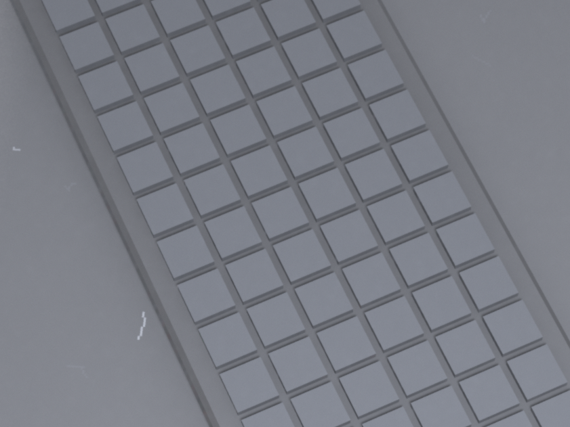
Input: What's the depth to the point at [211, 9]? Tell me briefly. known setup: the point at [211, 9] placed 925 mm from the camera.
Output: You said it's 925 mm.
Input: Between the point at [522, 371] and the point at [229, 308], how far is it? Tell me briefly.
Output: I get 118 mm.
